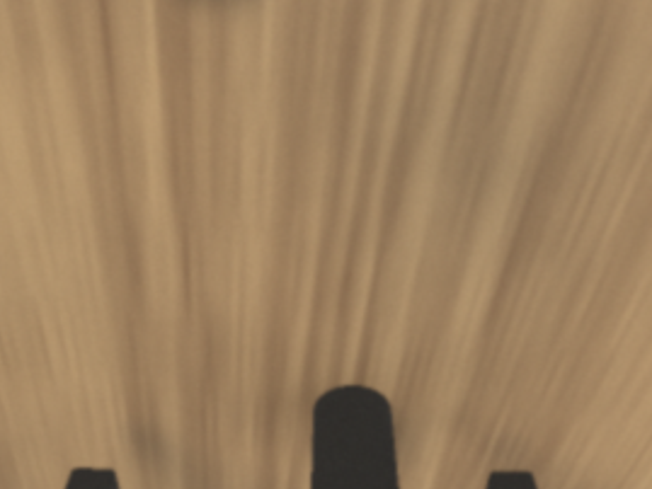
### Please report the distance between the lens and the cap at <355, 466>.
10.9 centimetres

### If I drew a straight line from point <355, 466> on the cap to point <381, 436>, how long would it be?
0.9 centimetres

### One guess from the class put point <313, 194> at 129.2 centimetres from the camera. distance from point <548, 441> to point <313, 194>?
8 centimetres

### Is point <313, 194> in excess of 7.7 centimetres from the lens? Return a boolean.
true

